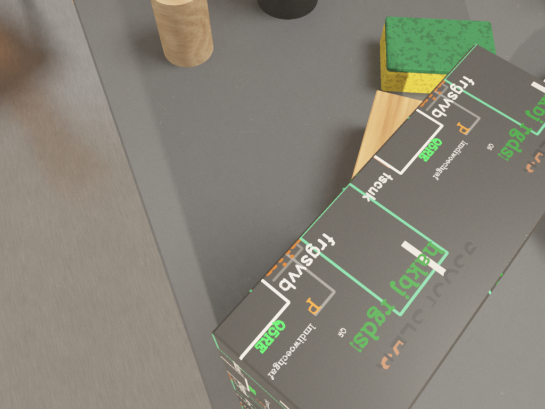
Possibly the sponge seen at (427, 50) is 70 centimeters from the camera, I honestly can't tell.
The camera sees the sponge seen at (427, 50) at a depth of 44.8 centimeters.
